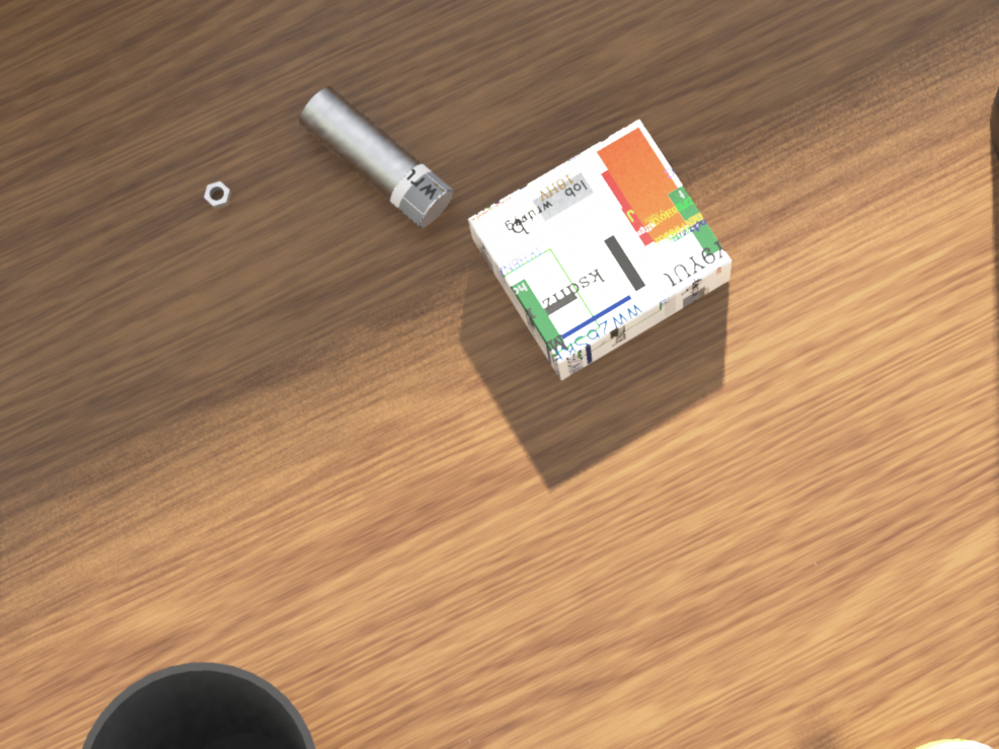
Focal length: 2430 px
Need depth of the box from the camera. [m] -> roughly 0.994m
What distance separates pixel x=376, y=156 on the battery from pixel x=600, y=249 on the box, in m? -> roughly 0.104m
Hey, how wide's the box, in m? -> roughly 0.084m
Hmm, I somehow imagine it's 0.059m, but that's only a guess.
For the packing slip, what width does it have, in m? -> roughly 0.084m
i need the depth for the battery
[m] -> roughly 1.013m
